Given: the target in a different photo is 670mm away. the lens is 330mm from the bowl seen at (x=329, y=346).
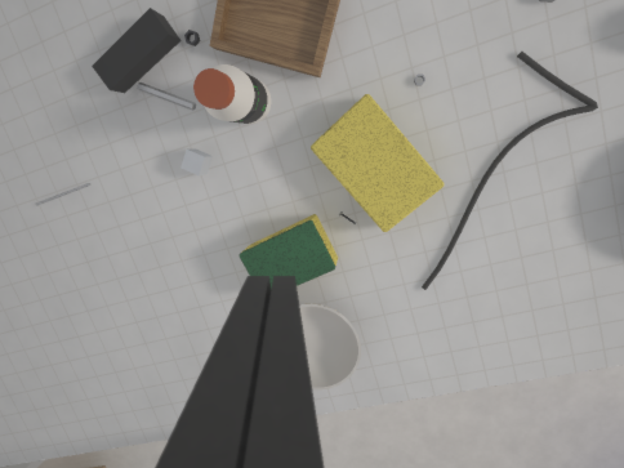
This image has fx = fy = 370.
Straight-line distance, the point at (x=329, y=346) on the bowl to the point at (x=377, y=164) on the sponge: 165mm.
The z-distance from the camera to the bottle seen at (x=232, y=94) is 227mm.
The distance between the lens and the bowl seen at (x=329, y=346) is 330mm.
